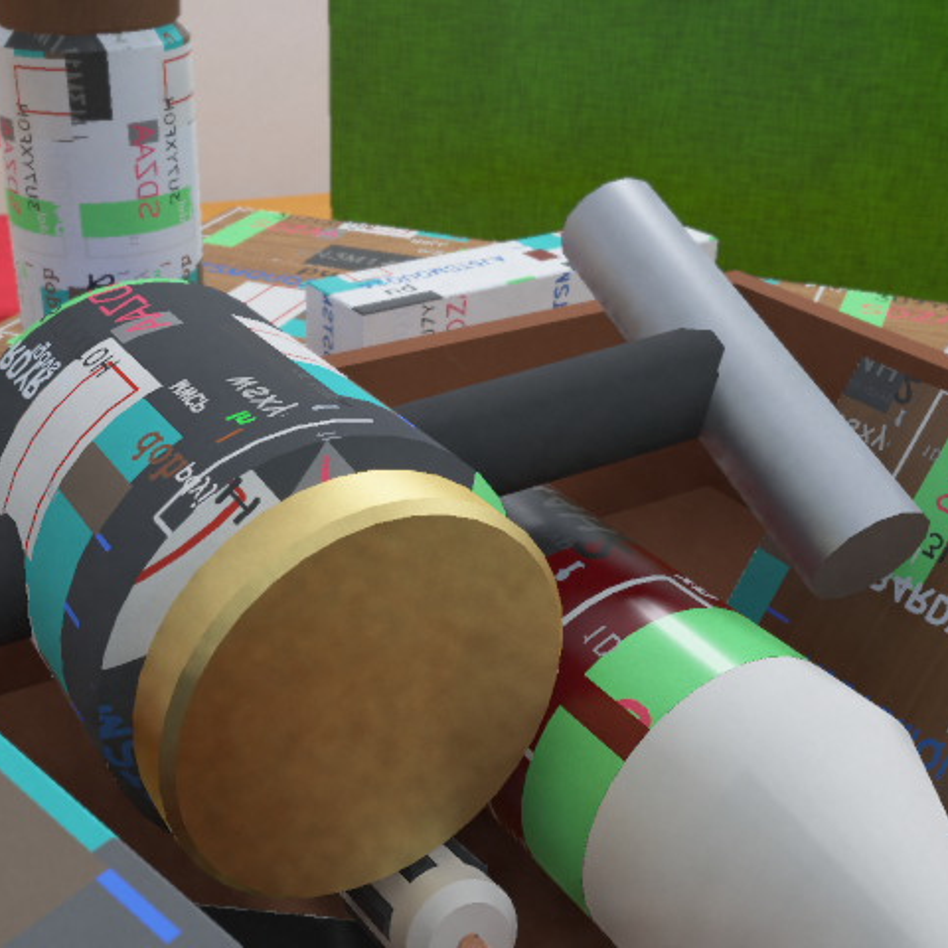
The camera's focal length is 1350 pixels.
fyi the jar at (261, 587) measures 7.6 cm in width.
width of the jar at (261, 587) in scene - 7.6 cm
